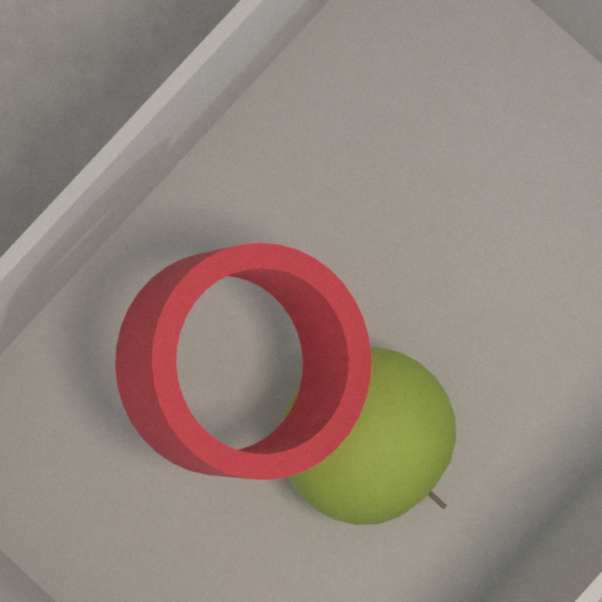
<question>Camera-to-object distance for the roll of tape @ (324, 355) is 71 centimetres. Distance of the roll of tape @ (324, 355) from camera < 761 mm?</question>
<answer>yes</answer>
